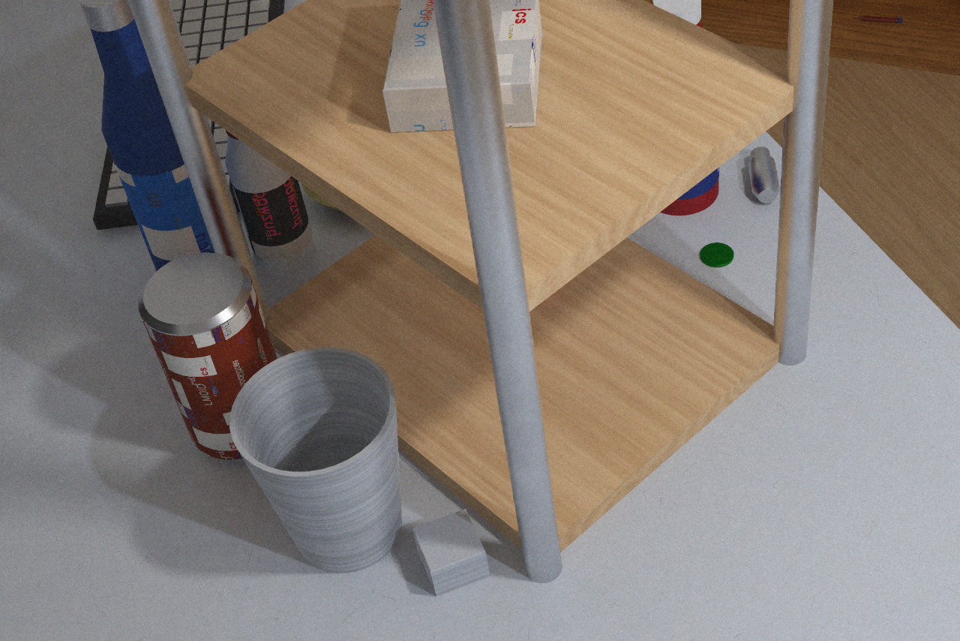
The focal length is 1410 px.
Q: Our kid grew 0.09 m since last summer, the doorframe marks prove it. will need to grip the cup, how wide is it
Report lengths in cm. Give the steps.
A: Distance ≈ 74.7 cm
Opposite edges: (267, 497), (396, 417)
Apparent size = √((396 - 267)² + (497 - 417)²) = 152 px
Actual size = distance · apparent size / focal length = 74.7 · 152 / 1410 = 8.1 cm
